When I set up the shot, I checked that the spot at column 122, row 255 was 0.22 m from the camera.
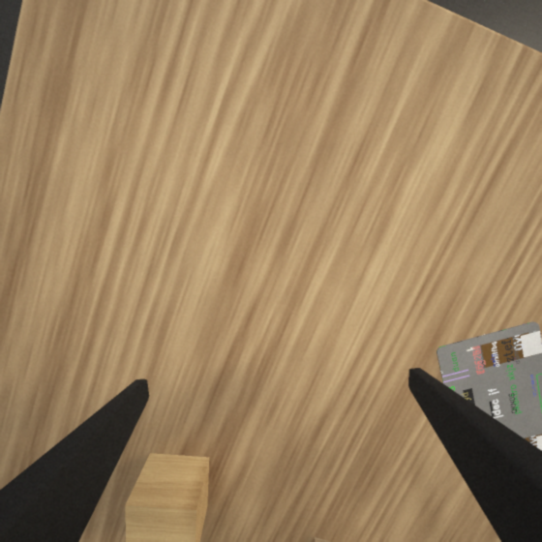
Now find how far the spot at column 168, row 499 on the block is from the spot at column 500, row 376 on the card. approx. 0.231 m
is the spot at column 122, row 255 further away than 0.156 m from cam yep
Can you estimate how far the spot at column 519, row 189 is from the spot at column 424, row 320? approx. 0.097 m
